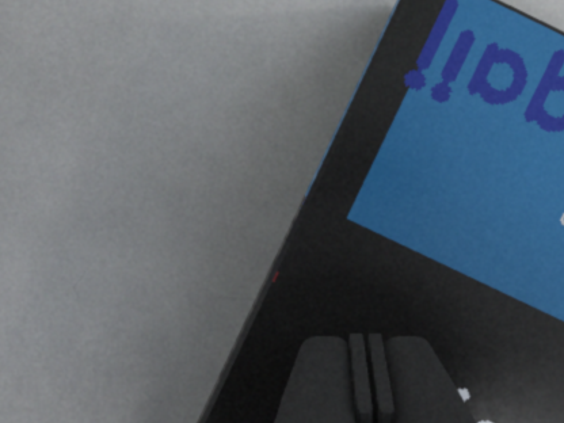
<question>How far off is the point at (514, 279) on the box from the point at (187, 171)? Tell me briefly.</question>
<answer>The distance is about 6.2 centimetres.</answer>
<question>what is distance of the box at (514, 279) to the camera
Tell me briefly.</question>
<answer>The depth is 10.9 centimetres.</answer>
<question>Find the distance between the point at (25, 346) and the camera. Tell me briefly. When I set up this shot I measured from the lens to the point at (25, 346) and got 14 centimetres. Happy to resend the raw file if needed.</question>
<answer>The camera is 14 centimetres from the point at (25, 346).</answer>
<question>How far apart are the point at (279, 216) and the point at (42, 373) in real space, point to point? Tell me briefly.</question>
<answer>Straight line: 5.3 centimetres.</answer>
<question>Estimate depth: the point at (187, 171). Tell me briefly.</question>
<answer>13.7 centimetres.</answer>
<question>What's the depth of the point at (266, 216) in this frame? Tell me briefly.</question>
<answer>13.7 centimetres from the camera.</answer>
